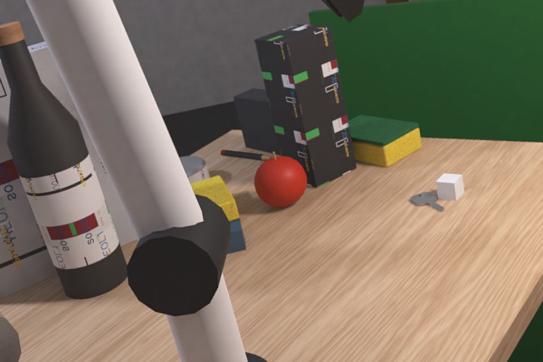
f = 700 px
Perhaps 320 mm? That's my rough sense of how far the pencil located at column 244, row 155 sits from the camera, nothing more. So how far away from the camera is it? The camera is 1073 mm from the pencil located at column 244, row 155.
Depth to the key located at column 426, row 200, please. Roughly 811 mm.
